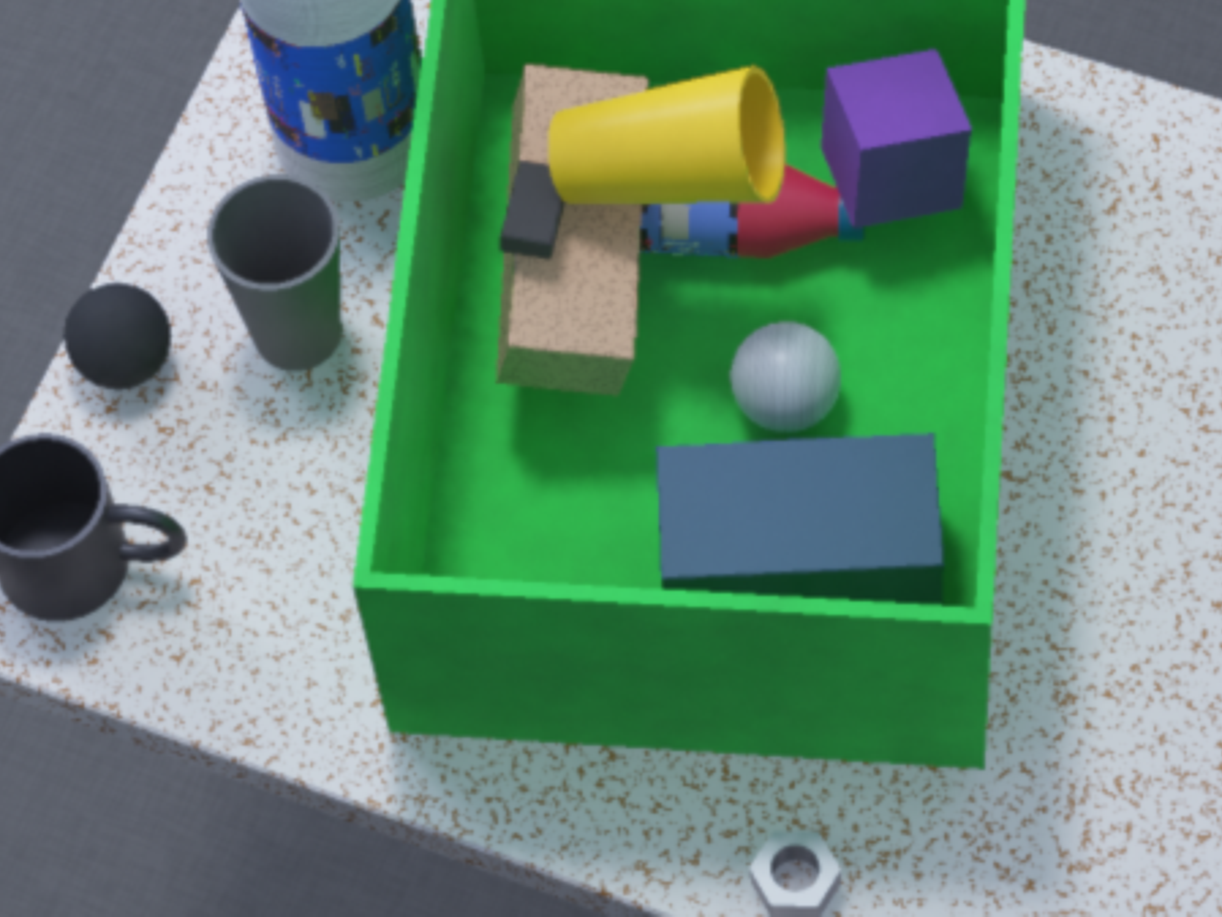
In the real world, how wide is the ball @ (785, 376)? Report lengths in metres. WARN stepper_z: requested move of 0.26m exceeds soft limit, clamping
~0.05m
